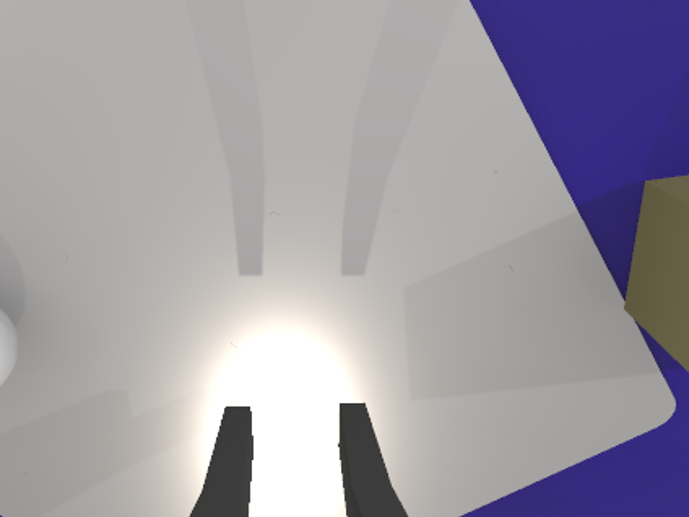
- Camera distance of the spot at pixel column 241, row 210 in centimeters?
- Approx. 13.8 cm.
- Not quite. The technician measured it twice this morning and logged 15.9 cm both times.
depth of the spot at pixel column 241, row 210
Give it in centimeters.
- 15.9 cm.
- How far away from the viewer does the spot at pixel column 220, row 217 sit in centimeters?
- Approx. 15.9 cm.
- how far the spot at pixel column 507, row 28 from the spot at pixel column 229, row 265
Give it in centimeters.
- Approx. 10 cm.
